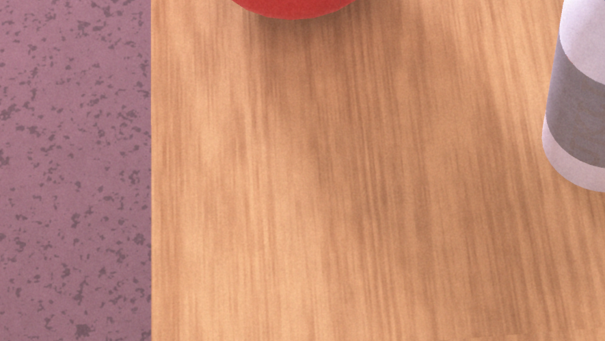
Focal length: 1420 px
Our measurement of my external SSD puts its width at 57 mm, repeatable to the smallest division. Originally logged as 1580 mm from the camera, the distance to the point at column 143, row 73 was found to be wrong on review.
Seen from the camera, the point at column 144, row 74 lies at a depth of 1731 mm.
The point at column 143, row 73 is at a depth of 1731 mm.
